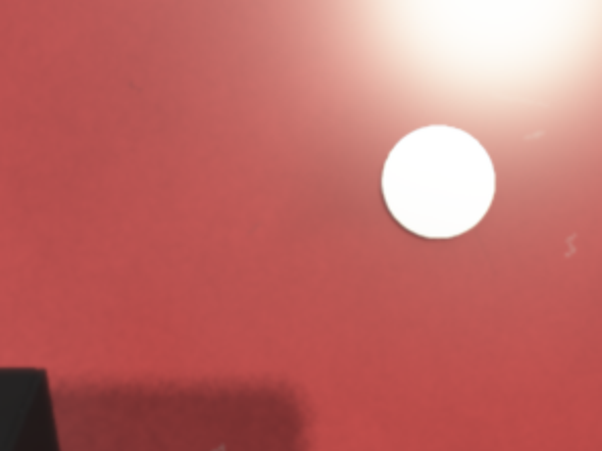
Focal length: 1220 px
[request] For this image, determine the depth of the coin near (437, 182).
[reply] 19.6 centimetres
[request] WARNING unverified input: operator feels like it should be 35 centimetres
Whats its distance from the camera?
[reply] 19.6 centimetres
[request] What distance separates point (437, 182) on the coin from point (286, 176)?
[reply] 2.5 centimetres
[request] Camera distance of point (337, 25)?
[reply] 19.7 centimetres
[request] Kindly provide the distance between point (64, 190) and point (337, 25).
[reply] 5.2 centimetres
